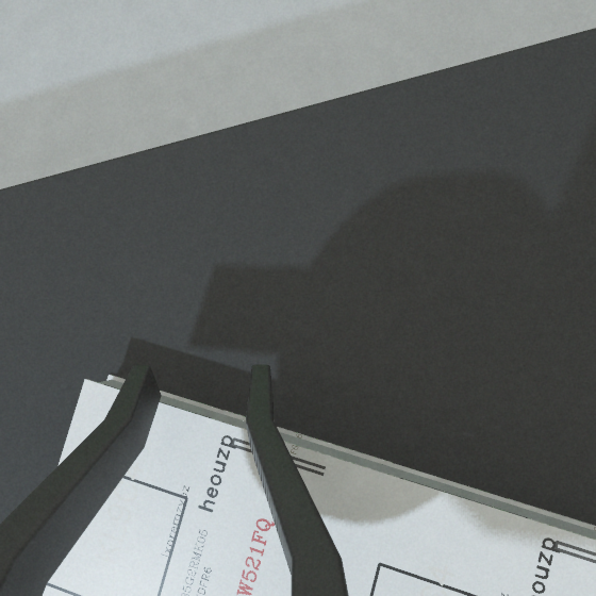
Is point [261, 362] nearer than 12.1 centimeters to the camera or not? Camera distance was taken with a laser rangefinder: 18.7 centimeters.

Nope.

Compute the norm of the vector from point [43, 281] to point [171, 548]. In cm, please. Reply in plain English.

13.9 centimeters

